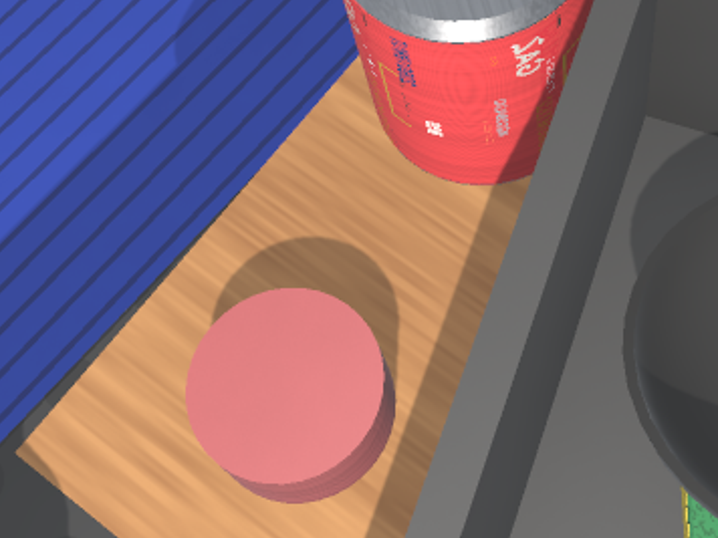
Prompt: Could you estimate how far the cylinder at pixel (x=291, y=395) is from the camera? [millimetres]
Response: 421 millimetres

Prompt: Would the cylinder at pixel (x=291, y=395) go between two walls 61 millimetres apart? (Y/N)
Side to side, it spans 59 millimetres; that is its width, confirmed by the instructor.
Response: Y

